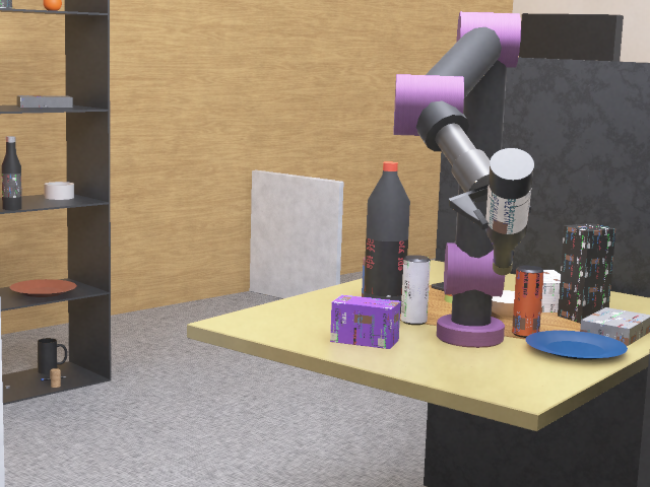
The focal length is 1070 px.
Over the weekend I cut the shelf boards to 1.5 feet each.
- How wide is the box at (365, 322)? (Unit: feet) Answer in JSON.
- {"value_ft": 0.4}
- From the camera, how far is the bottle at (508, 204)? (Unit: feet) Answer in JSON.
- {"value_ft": 4.9}
